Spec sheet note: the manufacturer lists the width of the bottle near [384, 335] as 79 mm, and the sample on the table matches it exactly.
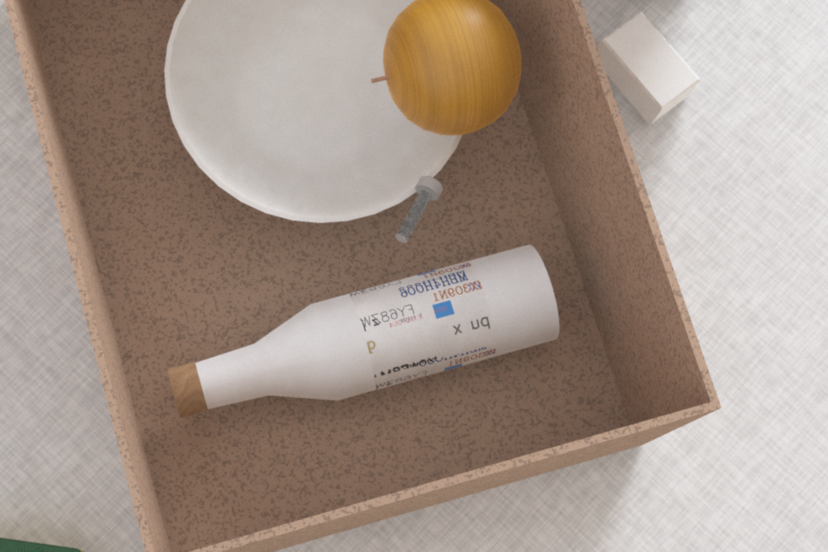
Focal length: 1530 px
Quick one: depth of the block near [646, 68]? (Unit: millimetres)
1301 mm
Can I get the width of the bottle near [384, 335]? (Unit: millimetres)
79 mm
